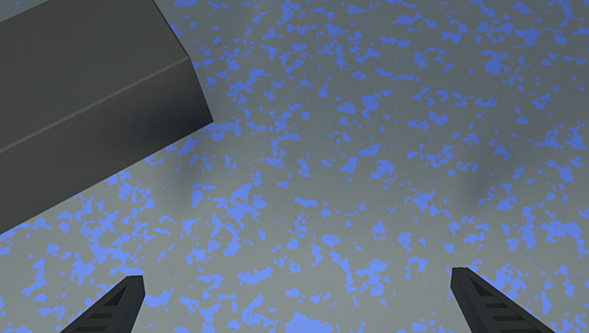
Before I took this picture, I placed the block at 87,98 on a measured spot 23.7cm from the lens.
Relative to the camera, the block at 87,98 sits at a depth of 23.7cm.
